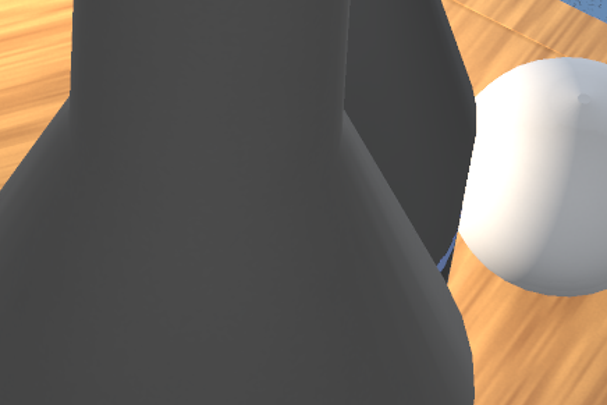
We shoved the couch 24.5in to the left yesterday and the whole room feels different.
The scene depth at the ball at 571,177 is 19.7in.
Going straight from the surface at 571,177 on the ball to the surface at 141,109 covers 10.8in.
